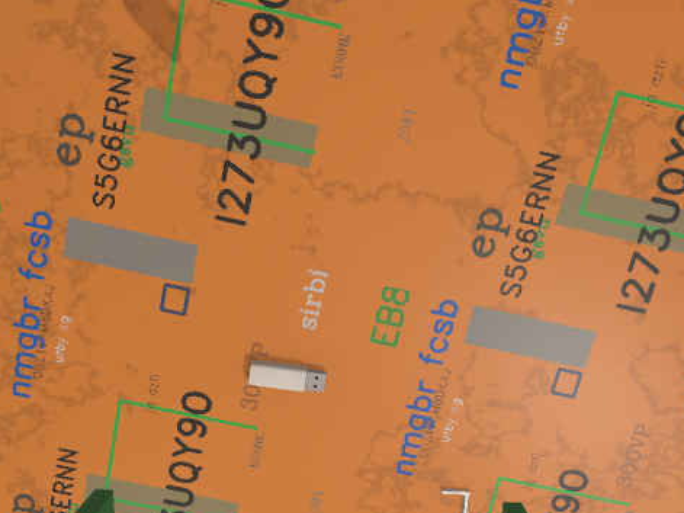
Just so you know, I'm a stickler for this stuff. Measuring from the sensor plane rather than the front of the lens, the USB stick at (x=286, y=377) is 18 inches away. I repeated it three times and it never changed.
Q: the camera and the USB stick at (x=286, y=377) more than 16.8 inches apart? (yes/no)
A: Yes.
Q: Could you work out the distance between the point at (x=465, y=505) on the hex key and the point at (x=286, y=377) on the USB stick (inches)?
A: I get 7 inches.
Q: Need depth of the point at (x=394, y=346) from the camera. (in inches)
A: That's 18.2 inches.
